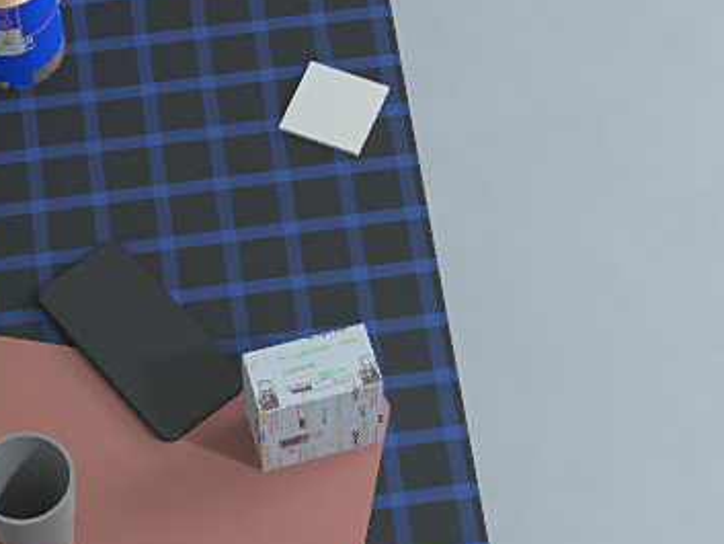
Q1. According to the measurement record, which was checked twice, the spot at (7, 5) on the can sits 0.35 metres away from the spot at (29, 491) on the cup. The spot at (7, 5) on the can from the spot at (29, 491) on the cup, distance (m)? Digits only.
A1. 0.35

